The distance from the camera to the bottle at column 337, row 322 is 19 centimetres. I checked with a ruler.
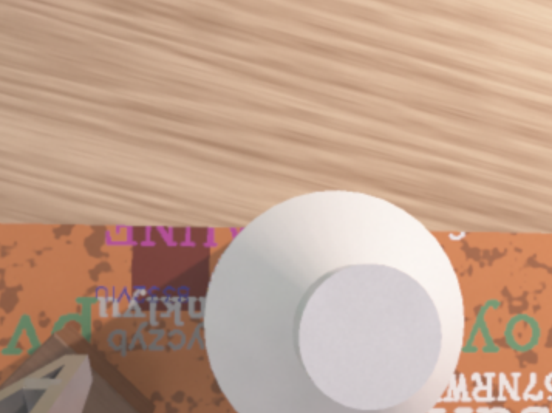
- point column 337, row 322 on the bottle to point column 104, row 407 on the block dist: 16 centimetres
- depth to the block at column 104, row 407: 31.5 centimetres
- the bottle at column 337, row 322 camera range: 19 centimetres
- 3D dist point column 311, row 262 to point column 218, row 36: 18.6 centimetres
